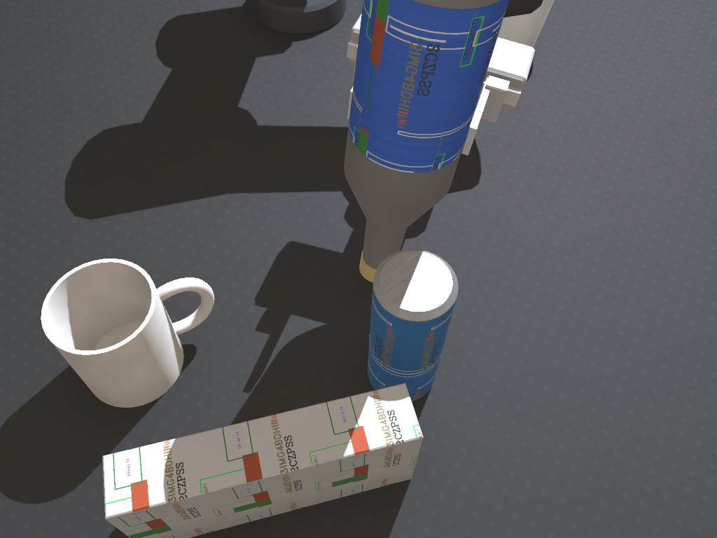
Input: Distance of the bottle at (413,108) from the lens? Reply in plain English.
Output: Roughly 356 millimetres.
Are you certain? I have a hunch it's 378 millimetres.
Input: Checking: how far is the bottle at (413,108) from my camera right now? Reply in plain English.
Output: It's 356 millimetres away.
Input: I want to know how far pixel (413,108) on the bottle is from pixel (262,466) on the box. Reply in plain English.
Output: Looks like 223 millimetres.
